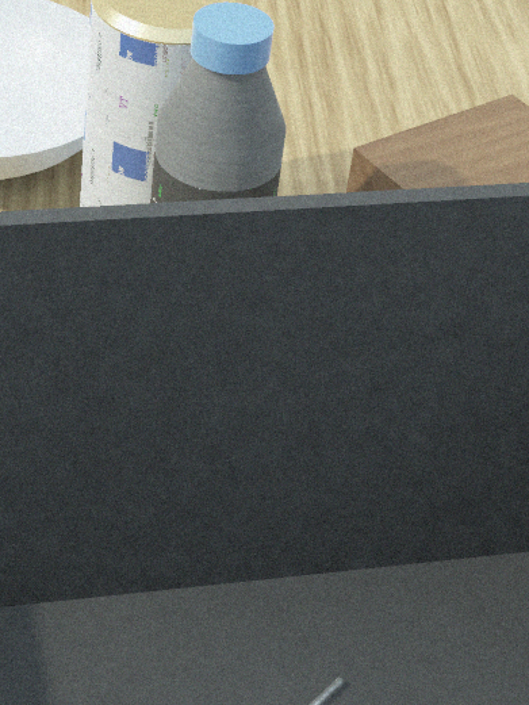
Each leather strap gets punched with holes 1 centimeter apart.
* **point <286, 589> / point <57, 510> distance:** 9 centimeters
